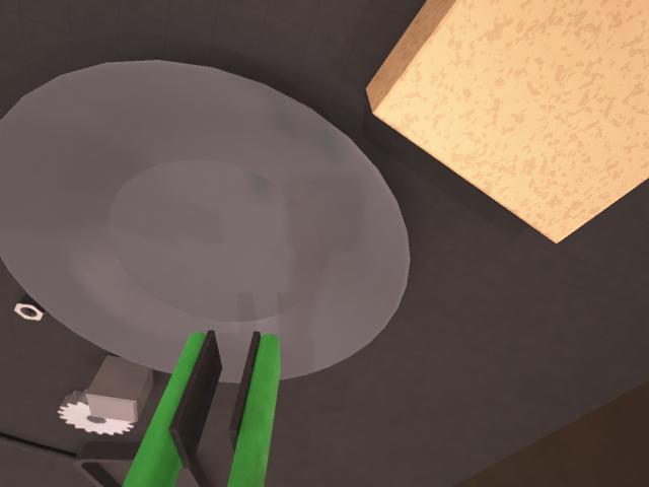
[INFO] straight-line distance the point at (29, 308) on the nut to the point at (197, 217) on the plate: 127 millimeters
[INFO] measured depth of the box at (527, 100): 98 millimeters
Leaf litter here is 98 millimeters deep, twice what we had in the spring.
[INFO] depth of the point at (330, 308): 182 millimeters
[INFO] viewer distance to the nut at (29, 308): 196 millimeters
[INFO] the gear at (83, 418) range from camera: 264 millimeters
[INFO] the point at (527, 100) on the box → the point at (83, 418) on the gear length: 340 millimeters
